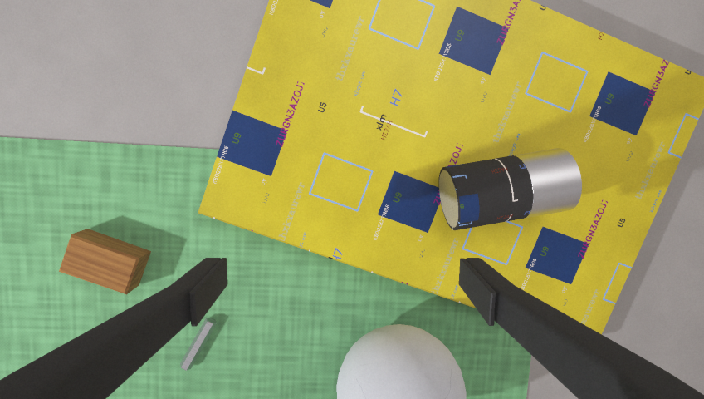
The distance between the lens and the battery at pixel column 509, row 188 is 19 centimeters.
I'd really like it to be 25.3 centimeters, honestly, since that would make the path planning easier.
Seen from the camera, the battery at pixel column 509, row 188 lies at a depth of 19 centimeters.
